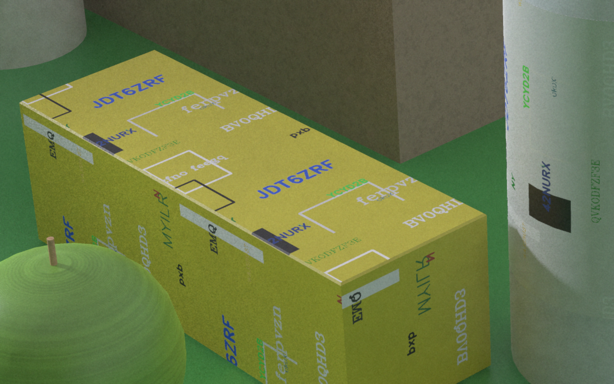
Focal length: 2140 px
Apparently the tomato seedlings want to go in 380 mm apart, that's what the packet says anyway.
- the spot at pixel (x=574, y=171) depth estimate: 735 mm.
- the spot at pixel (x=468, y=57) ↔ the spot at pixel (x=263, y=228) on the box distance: 216 mm.
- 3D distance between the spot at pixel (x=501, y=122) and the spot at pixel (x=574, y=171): 250 mm.
